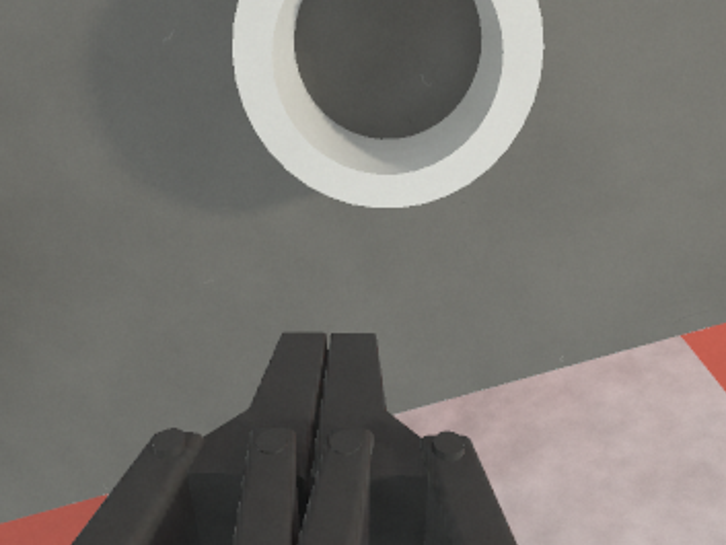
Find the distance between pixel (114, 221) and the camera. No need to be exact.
0.27 meters
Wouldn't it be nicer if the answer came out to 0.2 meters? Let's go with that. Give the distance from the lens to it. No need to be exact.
0.27 meters
